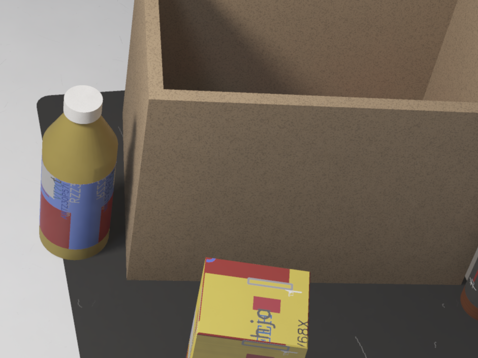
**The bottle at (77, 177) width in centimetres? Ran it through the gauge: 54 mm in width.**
5.4 centimeters

